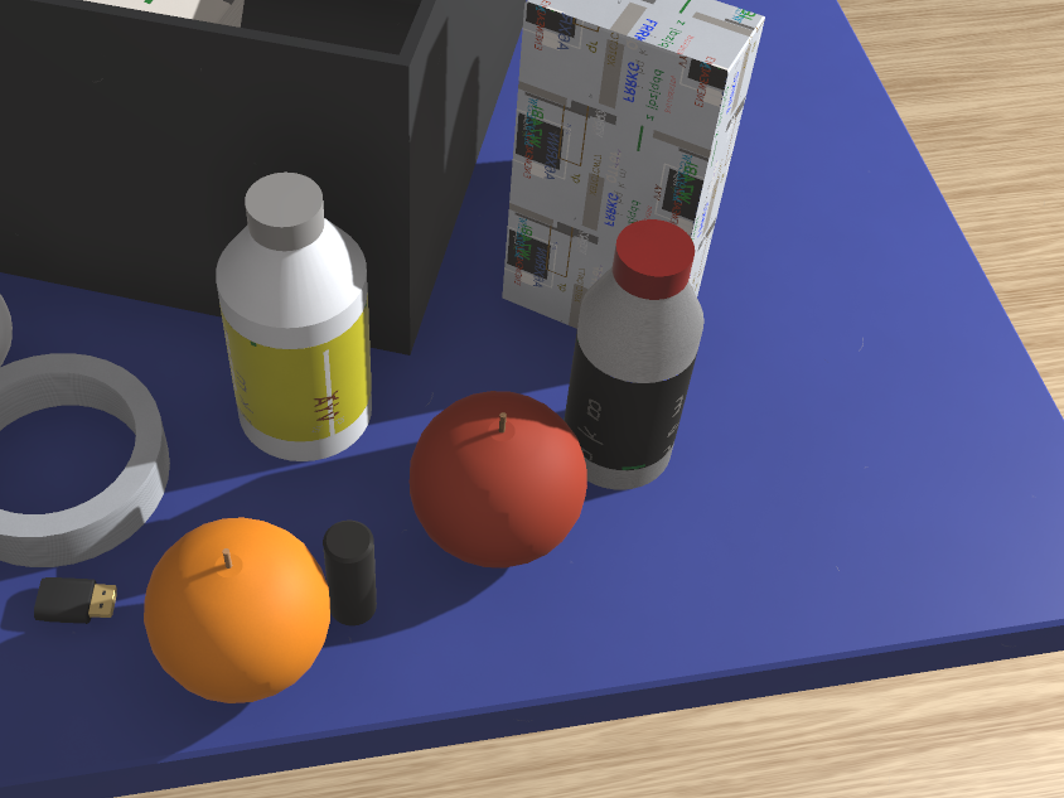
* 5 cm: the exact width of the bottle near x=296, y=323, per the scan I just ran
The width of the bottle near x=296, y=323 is 5 cm.
